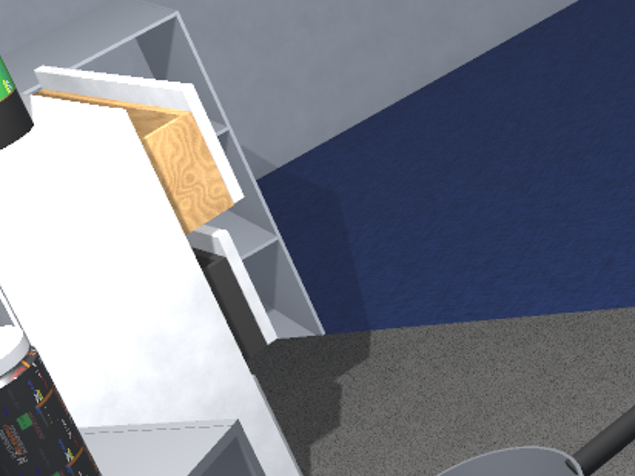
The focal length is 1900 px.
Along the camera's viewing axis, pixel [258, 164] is 500 centimetres out.
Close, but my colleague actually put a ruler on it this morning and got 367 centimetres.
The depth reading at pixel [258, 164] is 367 centimetres.
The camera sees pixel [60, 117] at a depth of 131 centimetres.
